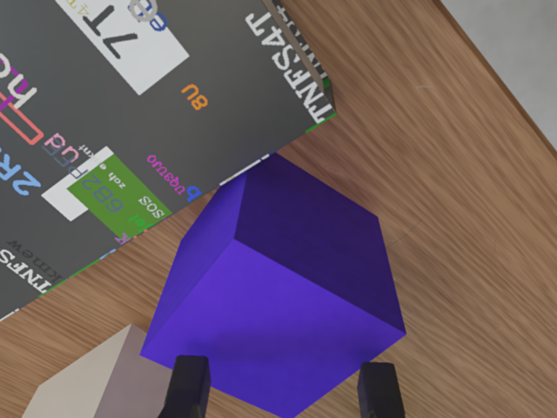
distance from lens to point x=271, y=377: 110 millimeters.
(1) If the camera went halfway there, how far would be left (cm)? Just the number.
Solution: 5.5
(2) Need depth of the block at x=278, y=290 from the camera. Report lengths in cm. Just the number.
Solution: 9.3
